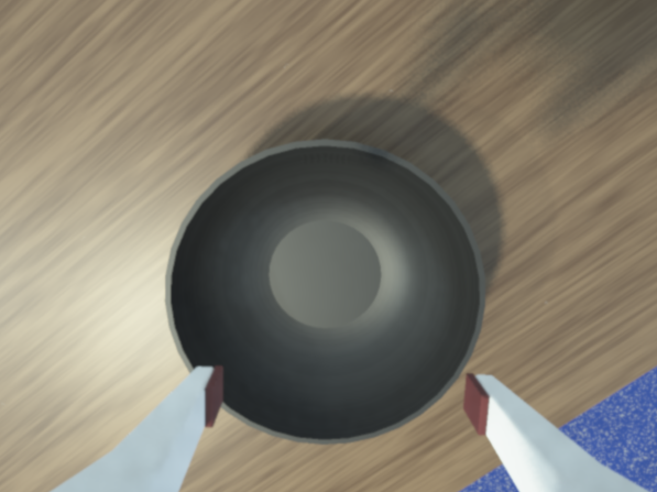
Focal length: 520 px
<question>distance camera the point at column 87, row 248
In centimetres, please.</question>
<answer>31.7 centimetres</answer>
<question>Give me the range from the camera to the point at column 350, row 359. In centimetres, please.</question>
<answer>32 centimetres</answer>
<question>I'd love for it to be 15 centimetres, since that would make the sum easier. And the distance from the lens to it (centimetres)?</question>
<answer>32 centimetres</answer>
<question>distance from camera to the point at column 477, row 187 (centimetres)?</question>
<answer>30.8 centimetres</answer>
